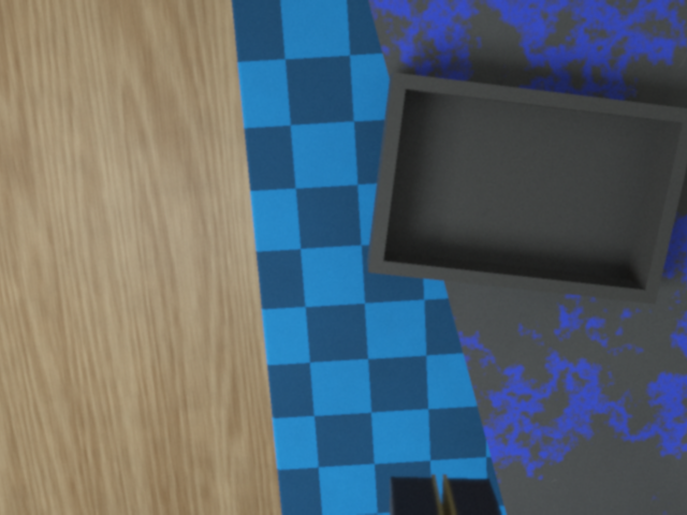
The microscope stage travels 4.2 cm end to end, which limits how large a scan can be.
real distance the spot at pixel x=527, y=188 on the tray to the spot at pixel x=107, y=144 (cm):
81.2
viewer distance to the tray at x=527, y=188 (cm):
38.1
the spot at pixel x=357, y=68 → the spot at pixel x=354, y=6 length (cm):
3.3
